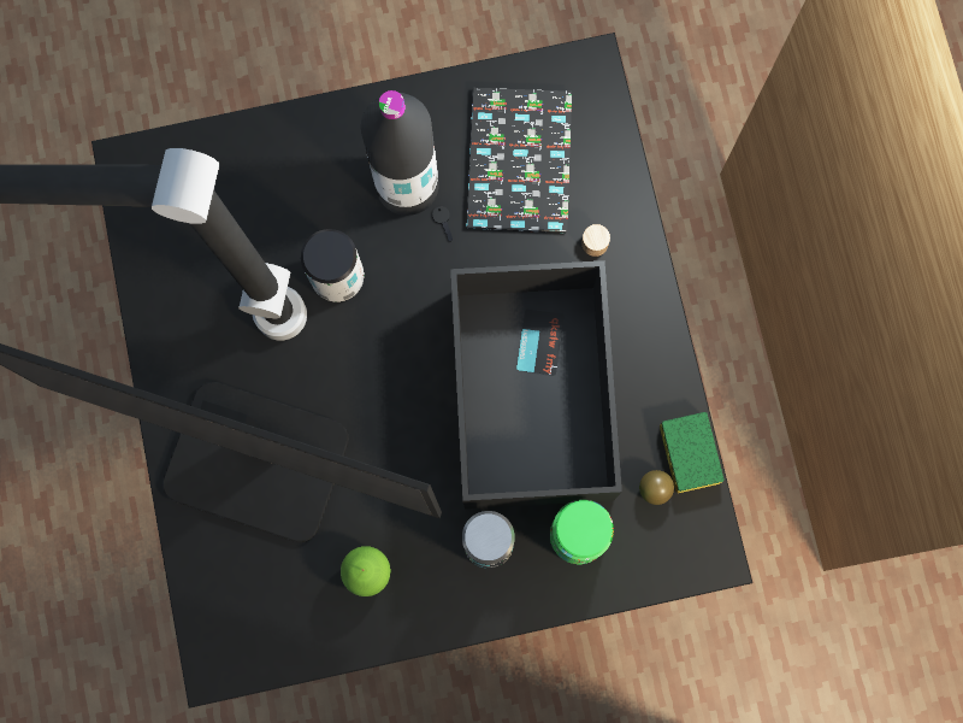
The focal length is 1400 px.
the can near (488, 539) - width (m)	0.06
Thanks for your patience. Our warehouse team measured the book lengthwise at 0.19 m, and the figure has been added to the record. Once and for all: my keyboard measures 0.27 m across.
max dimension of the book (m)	0.19
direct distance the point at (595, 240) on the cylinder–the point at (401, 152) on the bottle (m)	0.31
